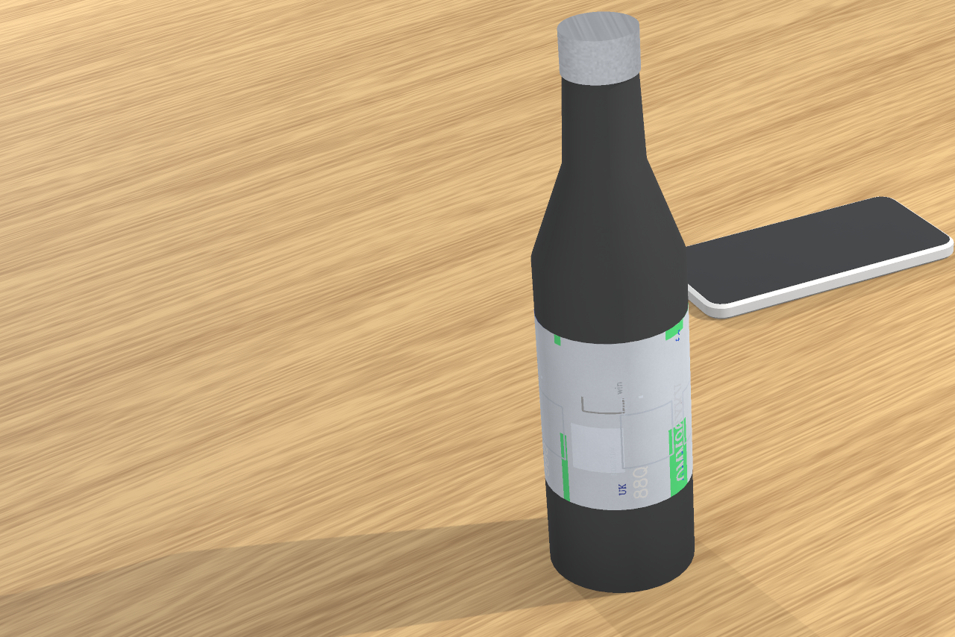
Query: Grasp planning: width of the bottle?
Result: 5.8cm
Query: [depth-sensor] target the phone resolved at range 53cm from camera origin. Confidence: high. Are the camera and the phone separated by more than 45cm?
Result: yes
